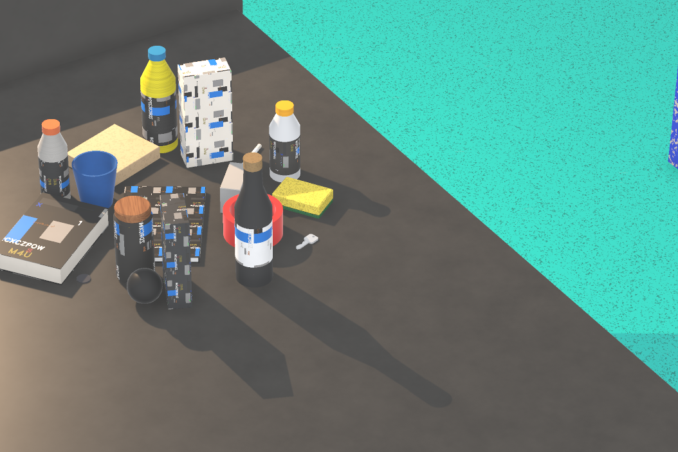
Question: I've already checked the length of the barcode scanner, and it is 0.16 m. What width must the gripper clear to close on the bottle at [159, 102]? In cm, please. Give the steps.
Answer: Depth: about 423.3 cm
Opposite edges: (140, 100), (175, 98)
Apparent span = sqrt((175 - 140)^2 + (100 - 98)^2) = 35 px
Focal length: about 2490 px
Real span = depth * apparent span / focal length = 423.3 * 35 / 2490 = 6.0 cm
